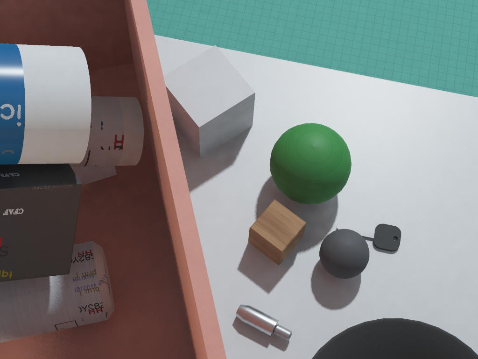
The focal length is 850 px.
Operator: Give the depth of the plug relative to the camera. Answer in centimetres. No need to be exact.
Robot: It's 66 cm away.
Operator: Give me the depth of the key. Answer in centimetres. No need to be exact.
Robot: Estimated at 70 cm.
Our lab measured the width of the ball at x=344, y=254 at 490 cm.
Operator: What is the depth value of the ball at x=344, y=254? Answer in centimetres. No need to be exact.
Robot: The ball at x=344, y=254 sits about 66 cm away.
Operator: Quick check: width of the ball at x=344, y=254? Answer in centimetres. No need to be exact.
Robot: It looks closer to 4 cm, so I'd double-check that 490 cm.
